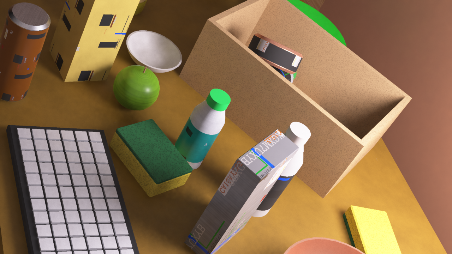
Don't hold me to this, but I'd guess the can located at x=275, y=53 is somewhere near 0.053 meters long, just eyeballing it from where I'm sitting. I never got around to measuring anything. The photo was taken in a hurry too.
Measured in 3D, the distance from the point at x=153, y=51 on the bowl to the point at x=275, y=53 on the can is 0.207 meters.
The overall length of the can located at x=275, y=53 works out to 0.083 meters.
